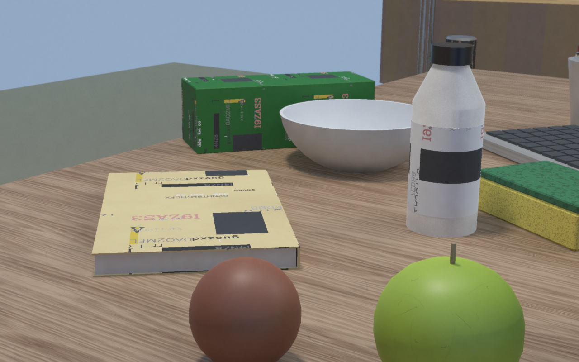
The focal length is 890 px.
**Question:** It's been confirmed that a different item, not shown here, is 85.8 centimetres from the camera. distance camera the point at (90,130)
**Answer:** 452.1 centimetres

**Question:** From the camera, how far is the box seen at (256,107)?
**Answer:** 89 centimetres

